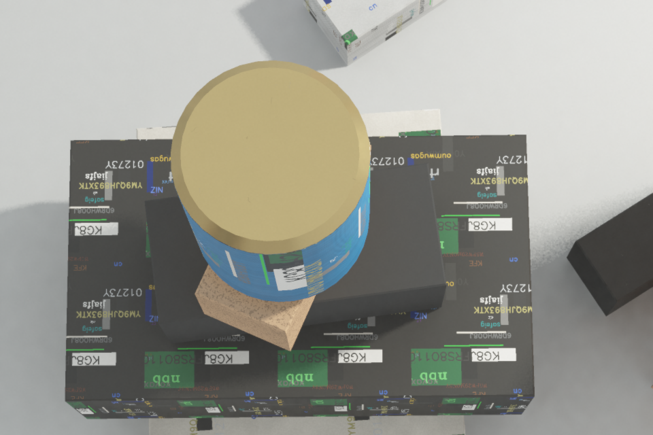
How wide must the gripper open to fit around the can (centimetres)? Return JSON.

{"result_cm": 7.2}

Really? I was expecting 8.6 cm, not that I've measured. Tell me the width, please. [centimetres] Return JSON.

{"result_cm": 7.2}

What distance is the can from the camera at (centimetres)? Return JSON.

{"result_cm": 69.7}

